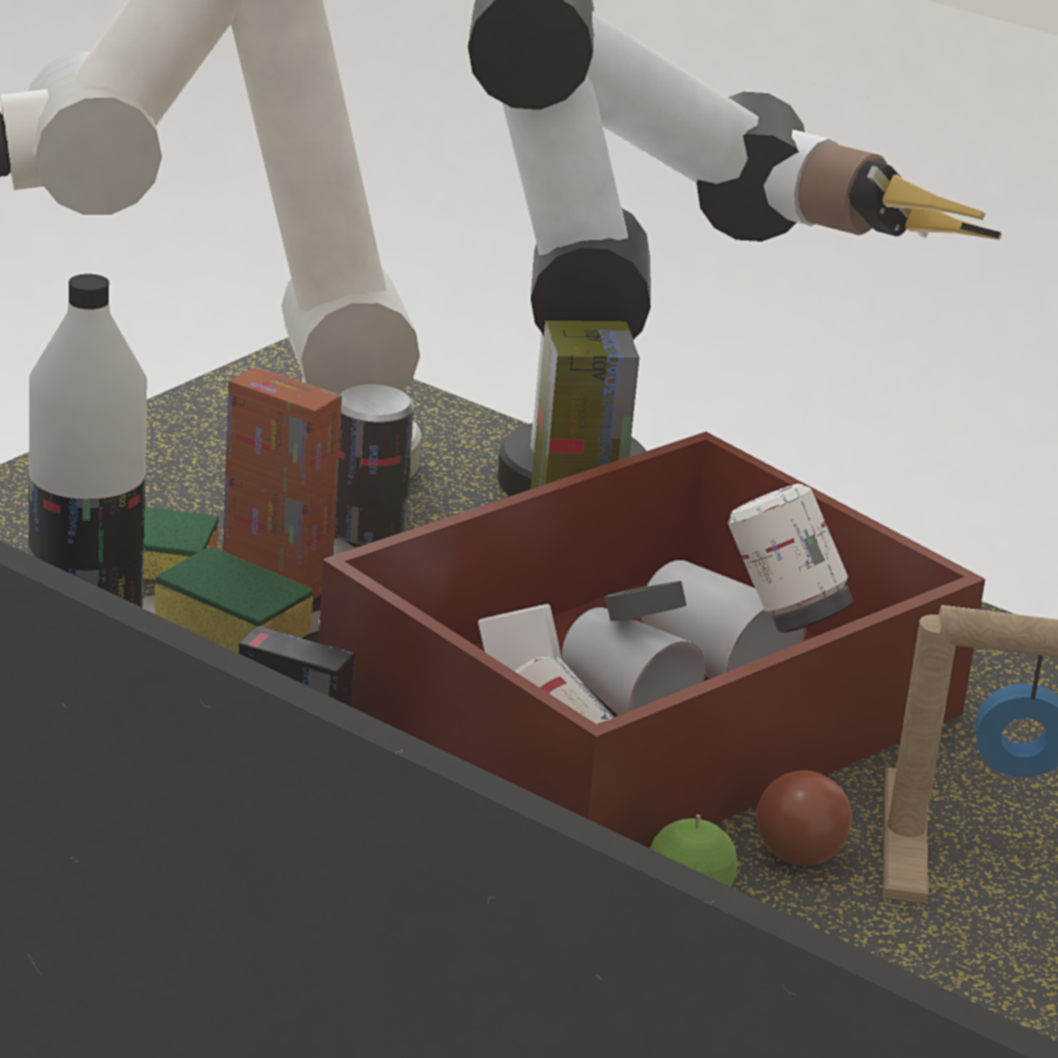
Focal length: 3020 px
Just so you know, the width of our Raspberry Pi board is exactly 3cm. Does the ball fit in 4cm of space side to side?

no

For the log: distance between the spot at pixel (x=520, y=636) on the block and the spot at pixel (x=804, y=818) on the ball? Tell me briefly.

approx 29cm

